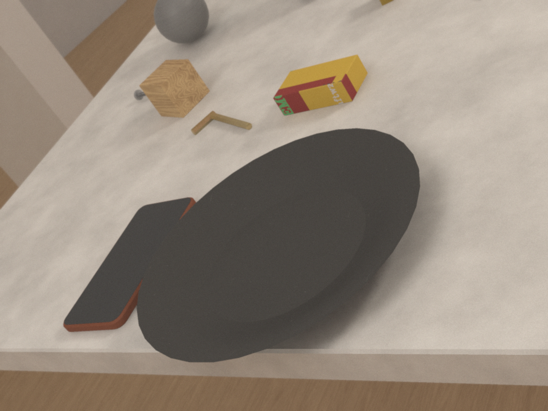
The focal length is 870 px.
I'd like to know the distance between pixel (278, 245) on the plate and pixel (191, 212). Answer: 9.9 cm.
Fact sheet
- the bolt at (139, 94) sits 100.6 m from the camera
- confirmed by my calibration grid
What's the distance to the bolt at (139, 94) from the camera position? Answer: It looks closer to 100.6 cm, so I'd double-check that 100.6 m.
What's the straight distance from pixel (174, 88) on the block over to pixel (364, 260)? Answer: 40.8 cm.
